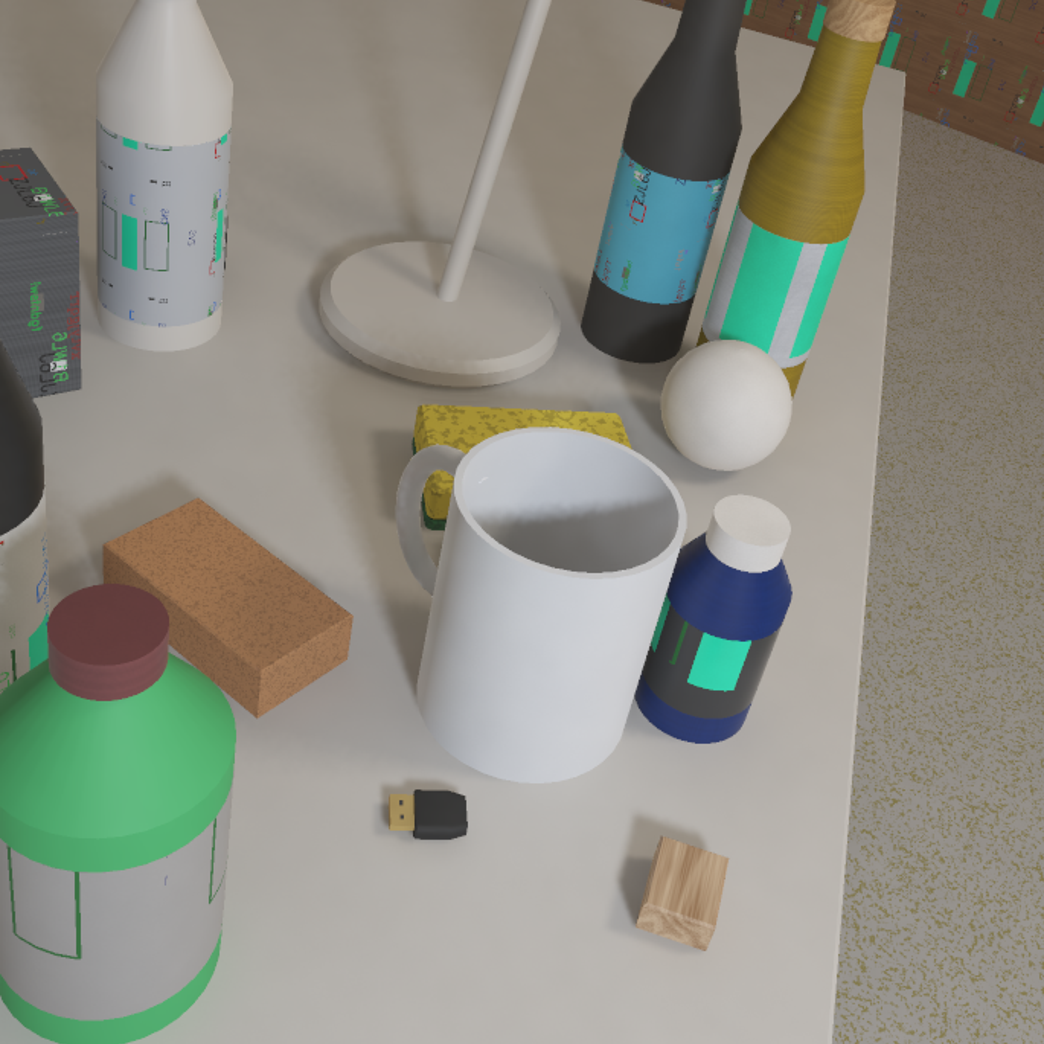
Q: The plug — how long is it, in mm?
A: ~27 millimeters
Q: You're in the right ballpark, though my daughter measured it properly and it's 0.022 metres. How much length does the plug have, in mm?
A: 22 millimeters
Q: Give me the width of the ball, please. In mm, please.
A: ~52 millimeters
